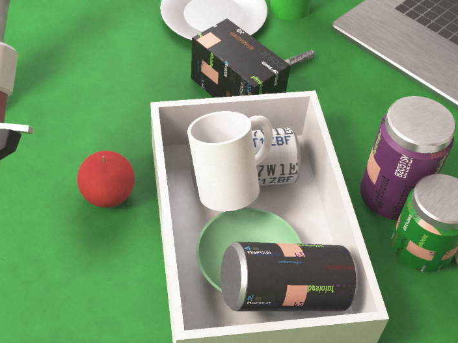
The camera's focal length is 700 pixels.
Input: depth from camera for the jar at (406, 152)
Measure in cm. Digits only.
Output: 73.2
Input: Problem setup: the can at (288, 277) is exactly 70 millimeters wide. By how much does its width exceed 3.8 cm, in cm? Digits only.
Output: 3.2
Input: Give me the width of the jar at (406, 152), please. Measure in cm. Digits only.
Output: 8.1
